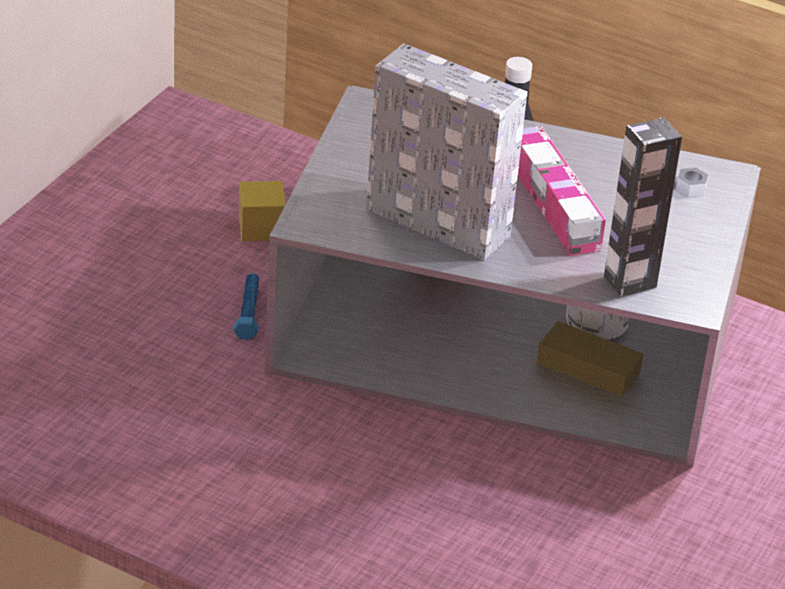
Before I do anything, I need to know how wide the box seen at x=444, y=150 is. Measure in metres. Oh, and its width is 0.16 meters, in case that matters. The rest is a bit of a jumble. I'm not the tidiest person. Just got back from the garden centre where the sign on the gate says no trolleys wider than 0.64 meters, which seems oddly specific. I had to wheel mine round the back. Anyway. 0.16 meters
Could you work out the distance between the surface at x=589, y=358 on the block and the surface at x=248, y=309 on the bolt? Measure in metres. 0.39 meters
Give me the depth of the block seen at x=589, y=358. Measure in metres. 2.61 meters
